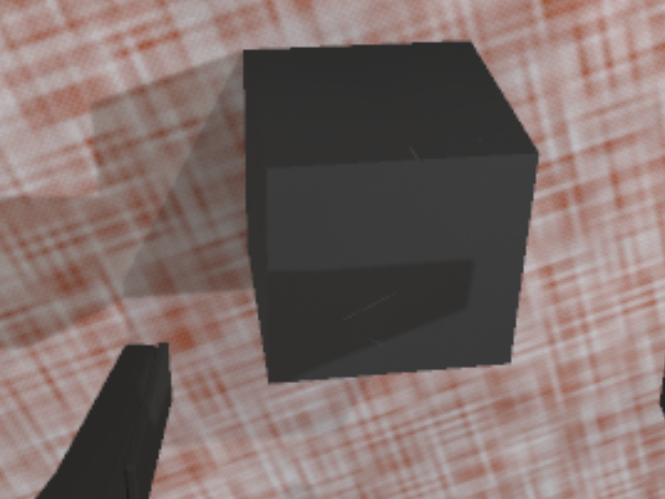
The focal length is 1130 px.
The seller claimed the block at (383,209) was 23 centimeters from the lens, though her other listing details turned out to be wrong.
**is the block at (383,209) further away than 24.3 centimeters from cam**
No.

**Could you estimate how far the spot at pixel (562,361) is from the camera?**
Roughly 29 centimeters.

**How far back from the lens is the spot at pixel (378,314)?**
Roughly 21.1 centimeters.

